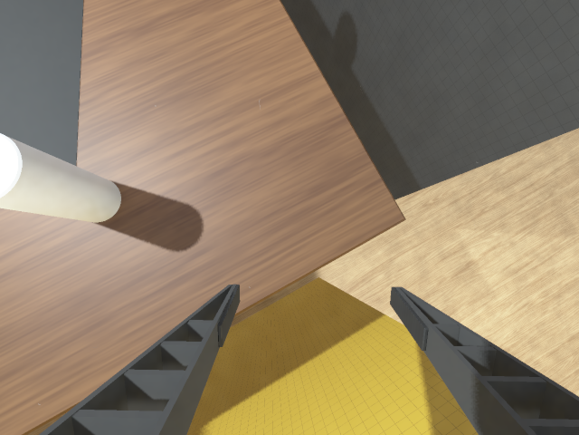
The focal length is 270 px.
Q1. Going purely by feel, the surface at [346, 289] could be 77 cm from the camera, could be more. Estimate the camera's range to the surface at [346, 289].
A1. 103 cm

